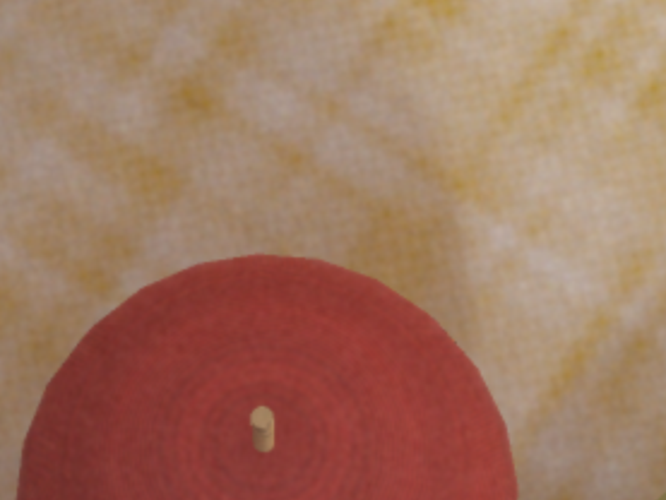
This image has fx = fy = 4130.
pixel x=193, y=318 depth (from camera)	19.2 inches
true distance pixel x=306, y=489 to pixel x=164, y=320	1.1 inches
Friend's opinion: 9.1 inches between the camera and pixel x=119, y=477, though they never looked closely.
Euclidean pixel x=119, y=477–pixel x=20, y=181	3.1 inches
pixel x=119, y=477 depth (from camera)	19 inches
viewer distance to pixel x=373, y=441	18.9 inches
